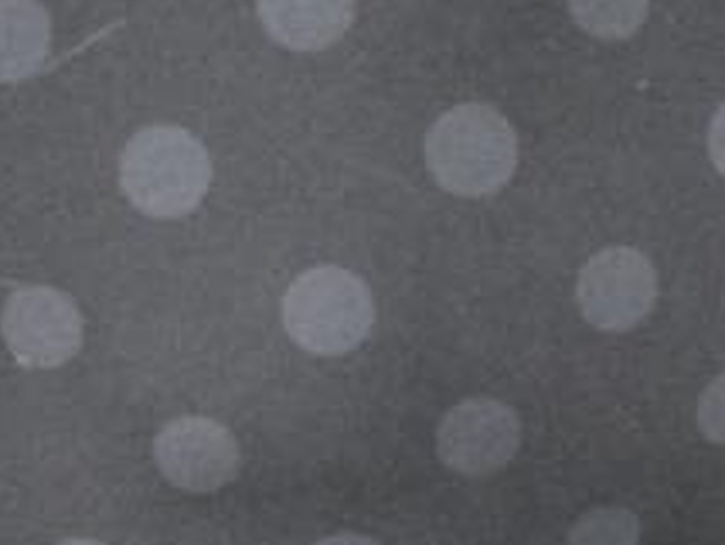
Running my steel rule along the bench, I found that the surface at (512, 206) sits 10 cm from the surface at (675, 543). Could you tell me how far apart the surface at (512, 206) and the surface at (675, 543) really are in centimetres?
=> 10
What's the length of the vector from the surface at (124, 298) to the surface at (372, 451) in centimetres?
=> 6.5
